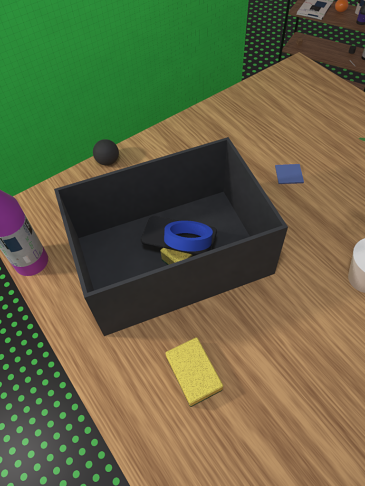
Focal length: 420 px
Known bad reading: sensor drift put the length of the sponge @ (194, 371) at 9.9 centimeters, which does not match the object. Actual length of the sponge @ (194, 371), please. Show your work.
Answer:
Distance from the camera: about 76.6 cm
Edge pixels: (180, 344), (207, 398)
Size in the image = sqrt((207 - 180)^2 + (398 - 344)^2) = 60 px
Actual size = distance from the camera * size in the image / focal length = 76.6 * 60 / 420 = 10.9 cm
